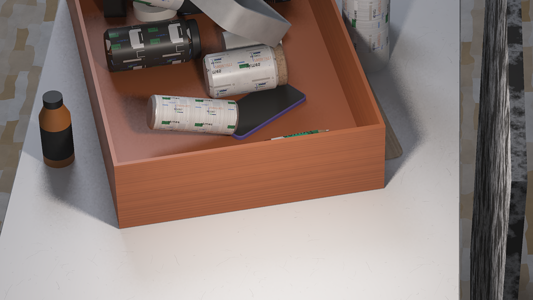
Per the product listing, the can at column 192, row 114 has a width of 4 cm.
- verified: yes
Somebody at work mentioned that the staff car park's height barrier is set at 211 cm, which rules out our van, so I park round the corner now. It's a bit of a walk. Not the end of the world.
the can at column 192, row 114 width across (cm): 4
